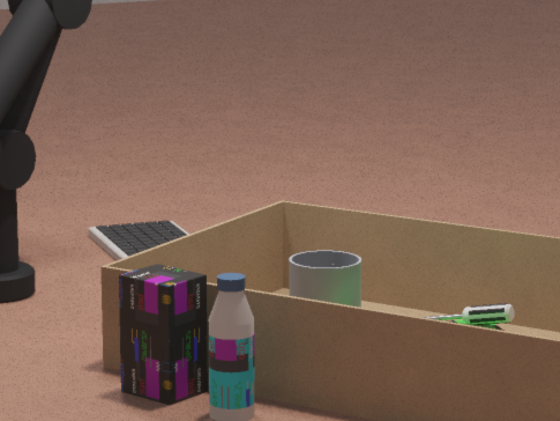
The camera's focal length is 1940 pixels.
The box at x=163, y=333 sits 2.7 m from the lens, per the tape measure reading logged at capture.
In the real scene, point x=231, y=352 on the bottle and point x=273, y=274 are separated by 0.7 m, point to point.
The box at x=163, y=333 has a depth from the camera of 2.7 m.
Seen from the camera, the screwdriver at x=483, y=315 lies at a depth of 2.9 m.
